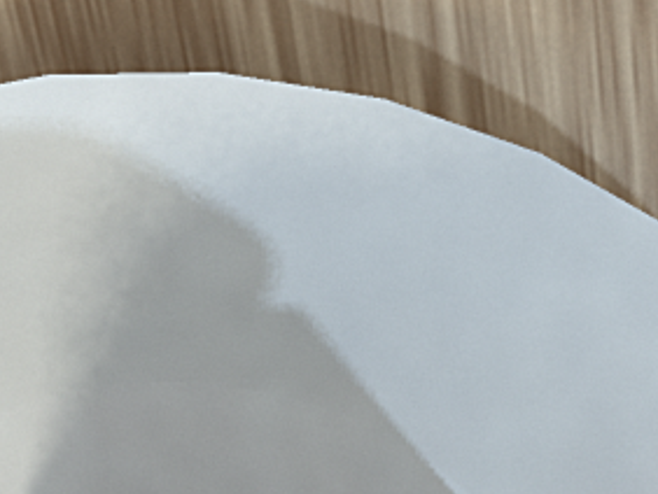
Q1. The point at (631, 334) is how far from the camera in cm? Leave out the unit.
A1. 13.1

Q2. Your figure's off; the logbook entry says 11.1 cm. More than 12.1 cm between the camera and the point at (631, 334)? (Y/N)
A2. N

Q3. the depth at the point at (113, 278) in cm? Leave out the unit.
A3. 11.2

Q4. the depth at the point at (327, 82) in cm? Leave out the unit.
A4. 11.6

